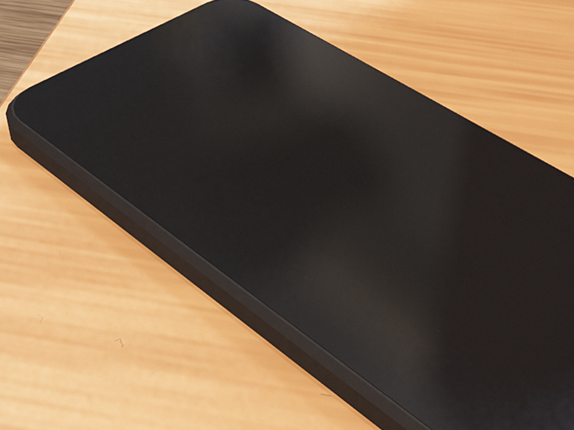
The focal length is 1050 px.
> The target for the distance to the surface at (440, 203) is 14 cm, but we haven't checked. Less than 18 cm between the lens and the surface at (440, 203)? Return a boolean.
False
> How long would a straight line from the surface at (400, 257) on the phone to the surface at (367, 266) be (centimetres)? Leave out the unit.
0.7
